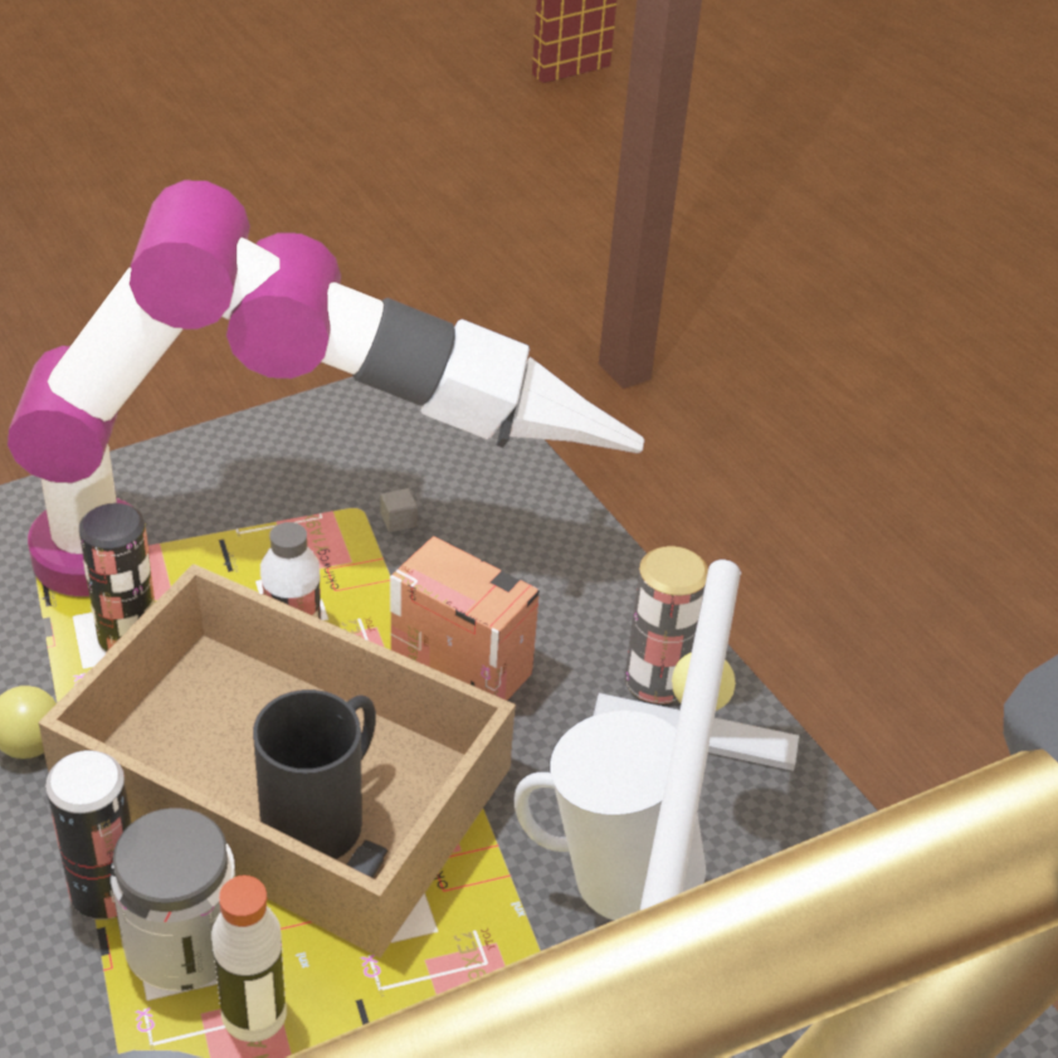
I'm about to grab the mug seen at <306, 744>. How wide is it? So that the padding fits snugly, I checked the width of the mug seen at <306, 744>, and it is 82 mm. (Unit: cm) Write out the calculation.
True span = 8.2 cm (as stated)
Answer: 8.2 cm
